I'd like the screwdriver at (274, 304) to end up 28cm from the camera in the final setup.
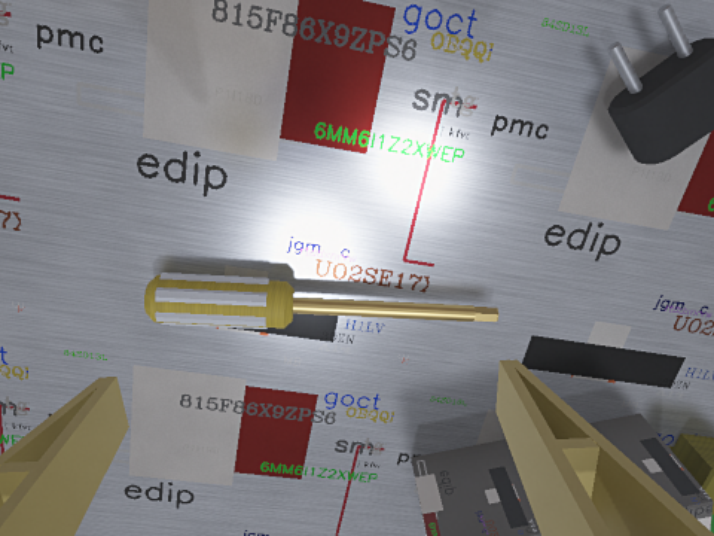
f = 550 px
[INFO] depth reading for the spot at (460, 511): 23cm
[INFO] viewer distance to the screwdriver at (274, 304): 21cm
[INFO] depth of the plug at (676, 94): 18cm
